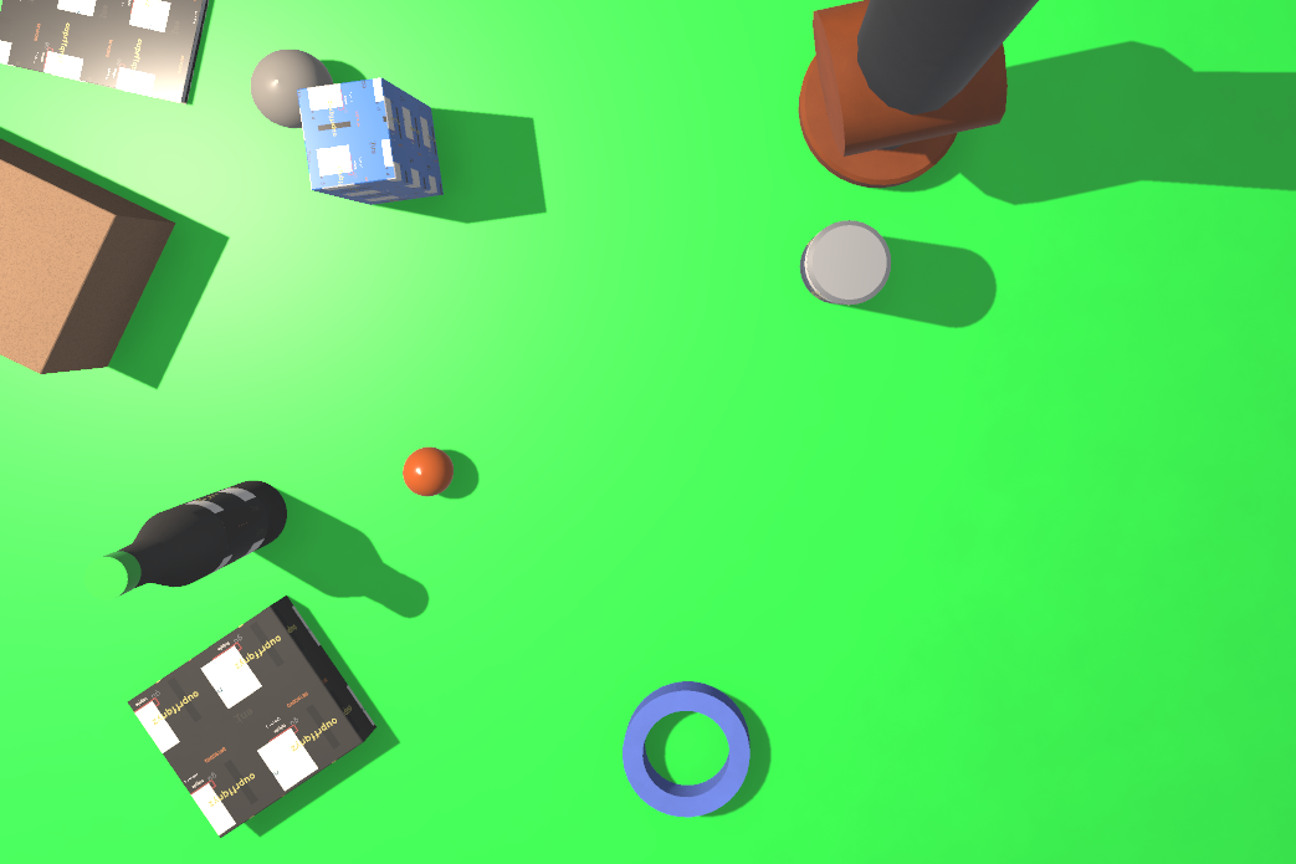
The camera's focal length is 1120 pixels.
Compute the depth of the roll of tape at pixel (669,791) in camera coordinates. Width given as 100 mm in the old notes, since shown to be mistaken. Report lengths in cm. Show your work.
Real size ≈ 10.9 cm
Edge pixels: (623, 749), (748, 749)
Size in pixels = 748 - 623 = 125 px
Distance from the camera = focal length · real size / size in pixels = 1120 · 10.9 / 125 = 97.7 cm
